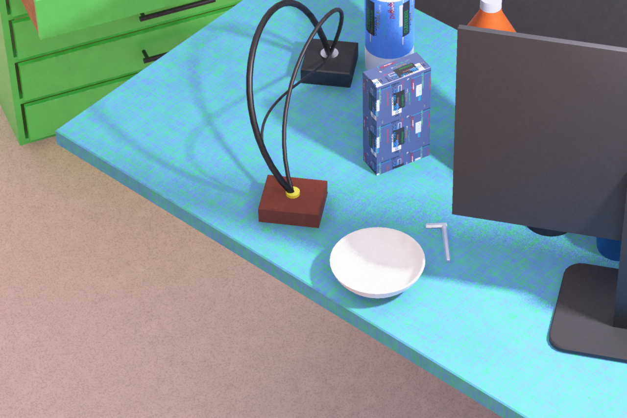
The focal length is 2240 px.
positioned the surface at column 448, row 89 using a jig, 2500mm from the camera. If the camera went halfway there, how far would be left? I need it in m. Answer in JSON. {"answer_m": 1.25}
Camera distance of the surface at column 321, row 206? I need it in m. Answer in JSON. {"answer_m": 2.34}
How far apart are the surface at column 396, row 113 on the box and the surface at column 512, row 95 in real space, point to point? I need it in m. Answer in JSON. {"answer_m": 0.29}
